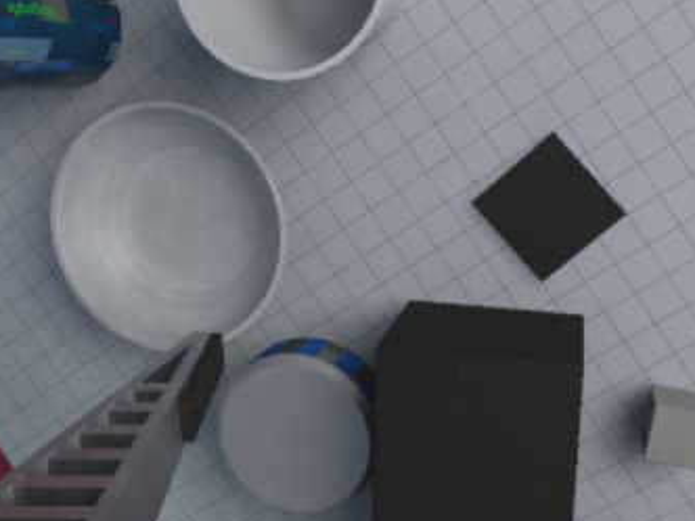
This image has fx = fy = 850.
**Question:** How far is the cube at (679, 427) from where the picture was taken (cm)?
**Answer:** 38.4

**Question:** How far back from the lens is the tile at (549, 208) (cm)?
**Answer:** 40

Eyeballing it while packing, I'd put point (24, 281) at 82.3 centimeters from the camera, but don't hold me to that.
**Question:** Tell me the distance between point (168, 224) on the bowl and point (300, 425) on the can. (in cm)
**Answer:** 12.6

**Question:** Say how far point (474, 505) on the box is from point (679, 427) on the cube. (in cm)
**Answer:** 10.2

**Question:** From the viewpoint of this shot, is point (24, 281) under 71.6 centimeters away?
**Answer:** Yes.

